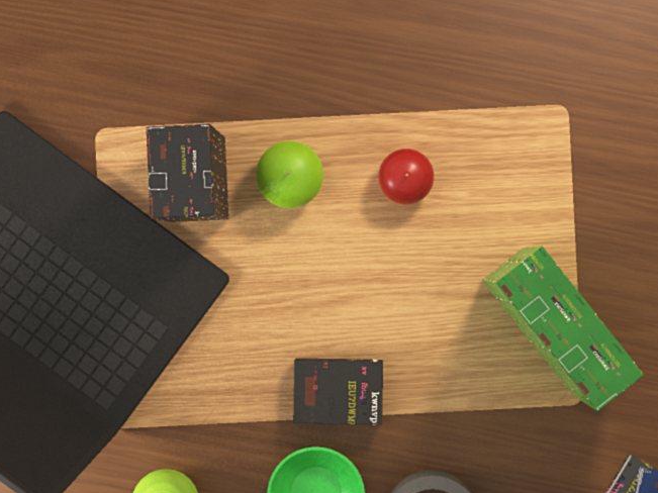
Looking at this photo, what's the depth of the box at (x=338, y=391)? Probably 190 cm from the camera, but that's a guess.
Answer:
175 cm
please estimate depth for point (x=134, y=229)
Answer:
178 cm
